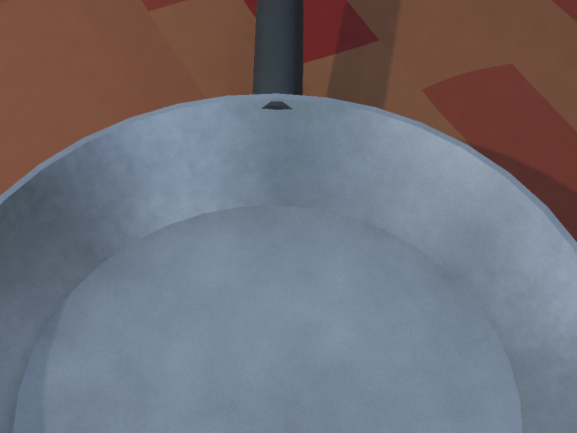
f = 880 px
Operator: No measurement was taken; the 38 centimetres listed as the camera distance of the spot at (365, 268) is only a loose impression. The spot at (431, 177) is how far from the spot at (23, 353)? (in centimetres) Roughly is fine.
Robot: ~17 centimetres
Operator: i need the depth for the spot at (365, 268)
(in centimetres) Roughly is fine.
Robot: ~36 centimetres
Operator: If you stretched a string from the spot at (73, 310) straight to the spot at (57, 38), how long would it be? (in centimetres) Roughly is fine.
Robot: ~18 centimetres
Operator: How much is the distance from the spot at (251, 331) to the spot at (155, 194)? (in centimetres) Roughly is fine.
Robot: ~7 centimetres
